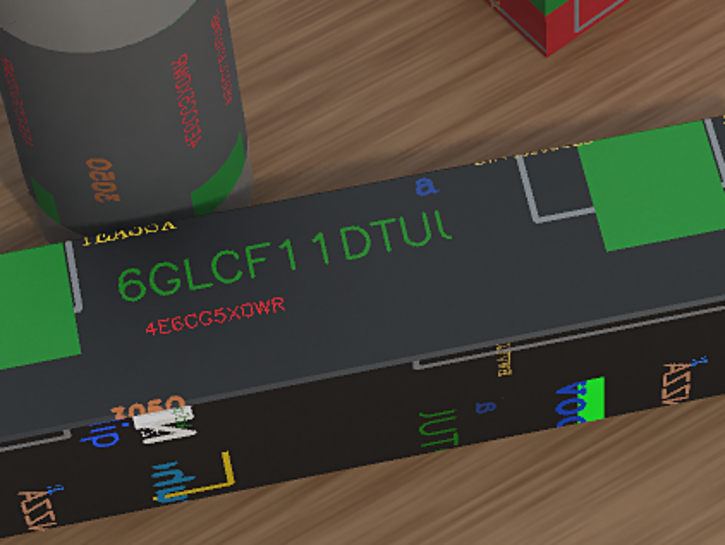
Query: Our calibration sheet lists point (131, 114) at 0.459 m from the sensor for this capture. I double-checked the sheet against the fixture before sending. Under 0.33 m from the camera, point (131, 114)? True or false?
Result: False
